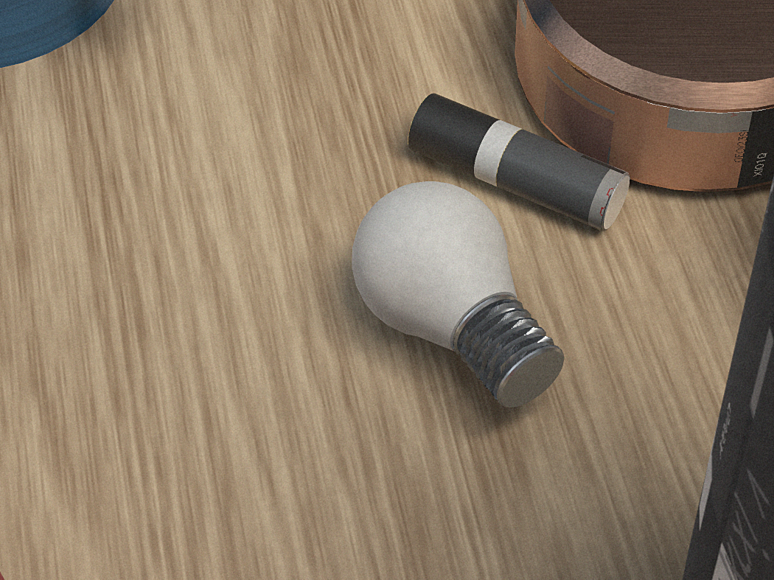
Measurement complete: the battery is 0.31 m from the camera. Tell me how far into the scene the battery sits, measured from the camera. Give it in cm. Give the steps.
Depth ~ 31.0 cm (your figure)
So the depth is 31.0 cm.
